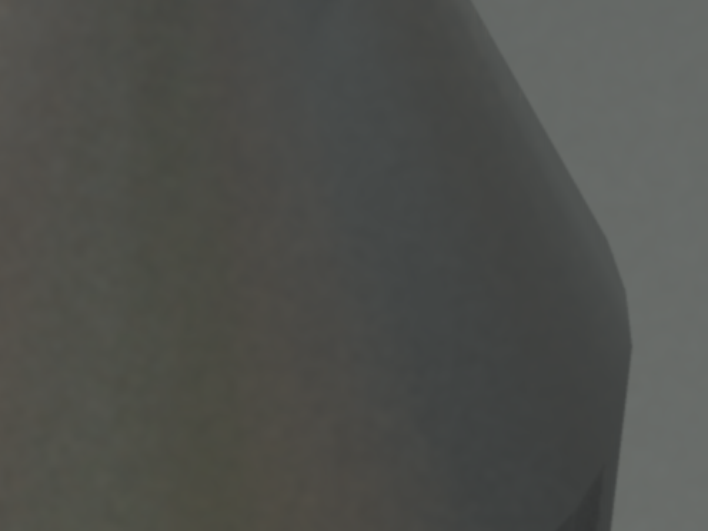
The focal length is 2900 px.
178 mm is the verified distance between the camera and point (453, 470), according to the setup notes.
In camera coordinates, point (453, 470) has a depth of 178 mm.
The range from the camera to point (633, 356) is 976 mm.
